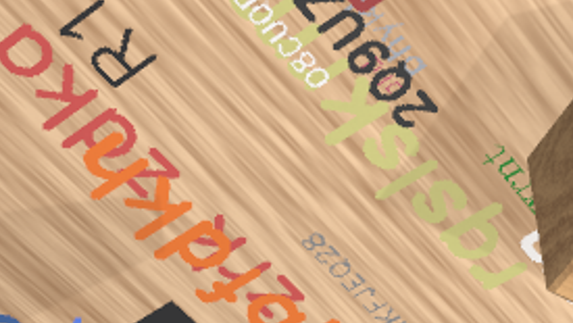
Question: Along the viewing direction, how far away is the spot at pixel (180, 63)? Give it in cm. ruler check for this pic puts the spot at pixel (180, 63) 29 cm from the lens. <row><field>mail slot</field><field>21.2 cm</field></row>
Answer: 29 cm.

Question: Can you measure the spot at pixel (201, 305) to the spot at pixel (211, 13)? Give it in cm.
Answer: 10 cm.

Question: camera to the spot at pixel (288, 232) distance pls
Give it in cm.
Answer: 31.7 cm.

